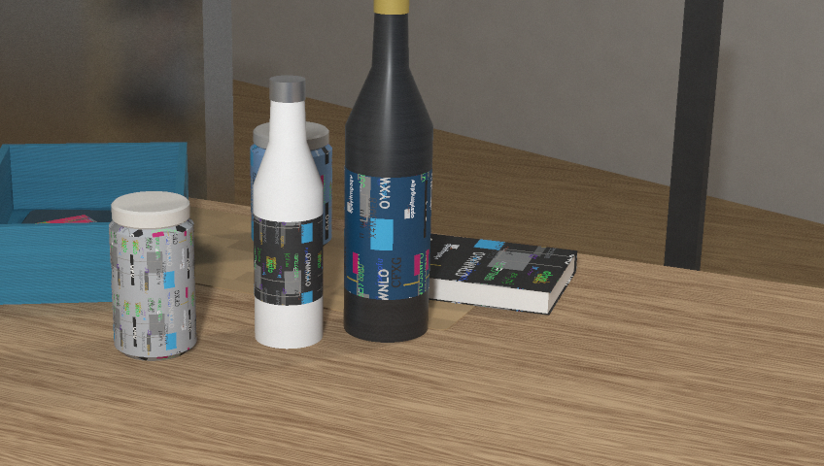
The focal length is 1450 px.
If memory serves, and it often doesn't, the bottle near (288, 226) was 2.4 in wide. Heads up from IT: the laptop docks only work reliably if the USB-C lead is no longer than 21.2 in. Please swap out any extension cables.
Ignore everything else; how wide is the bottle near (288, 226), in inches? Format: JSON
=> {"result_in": 2.3}
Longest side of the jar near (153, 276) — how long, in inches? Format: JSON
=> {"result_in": 5.6}
